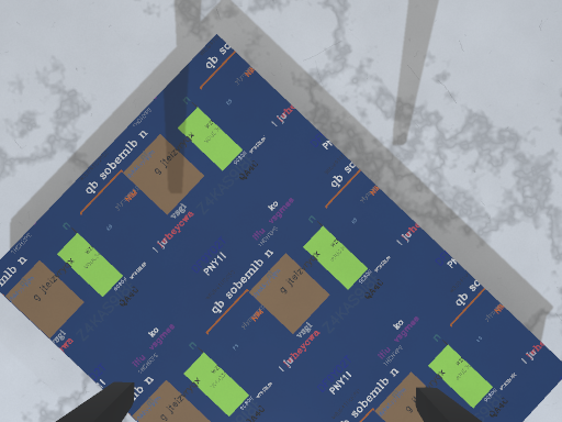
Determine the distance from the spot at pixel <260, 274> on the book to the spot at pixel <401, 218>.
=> 0.072 meters.
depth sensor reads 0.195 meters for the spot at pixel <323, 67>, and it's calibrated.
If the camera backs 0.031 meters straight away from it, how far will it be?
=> 0.226 meters.
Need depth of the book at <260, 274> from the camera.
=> 0.176 meters.
